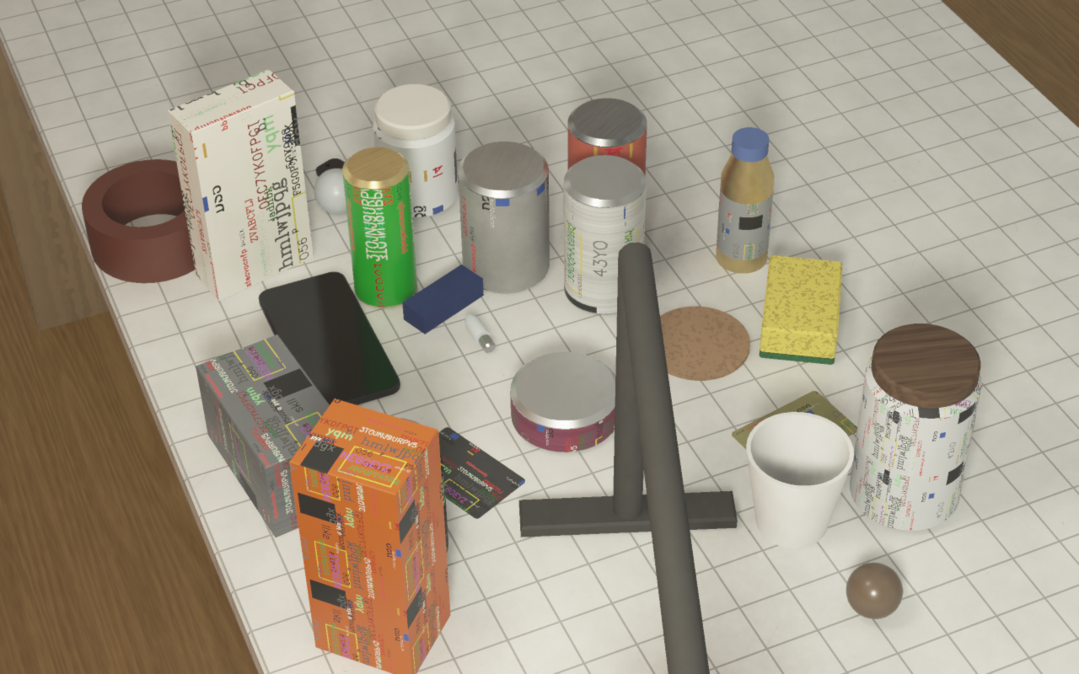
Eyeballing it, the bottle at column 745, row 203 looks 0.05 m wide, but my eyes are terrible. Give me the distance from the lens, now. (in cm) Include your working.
Real span ≈ 4.3 cm
Opposite edges: (719, 198), (771, 202)
Span in pixels = √((771 − 719)² + (202 − 198)²) = 52 px
Focal length ≈ 1940 px
Distance = focal length × real span ÷ span in pixels = 1940 × 4.3 ÷ 52 = 160.4 cm
